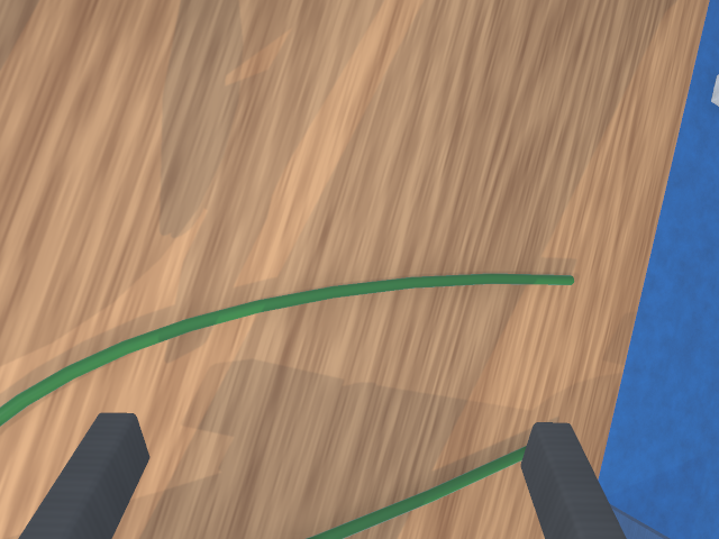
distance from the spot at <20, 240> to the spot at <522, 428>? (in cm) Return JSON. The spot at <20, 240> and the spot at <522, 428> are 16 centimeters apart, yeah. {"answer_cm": 16}
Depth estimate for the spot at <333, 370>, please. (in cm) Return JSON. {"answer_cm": 13.5}
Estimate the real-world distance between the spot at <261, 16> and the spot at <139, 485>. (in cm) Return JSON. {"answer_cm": 13.1}
